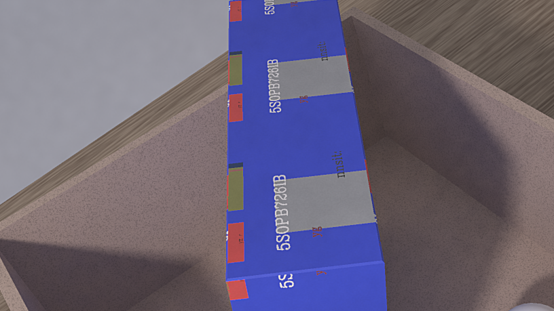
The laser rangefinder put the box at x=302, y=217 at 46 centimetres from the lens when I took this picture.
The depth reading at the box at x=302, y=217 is 46 centimetres.
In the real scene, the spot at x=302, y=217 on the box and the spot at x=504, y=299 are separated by 29 centimetres, point to point.
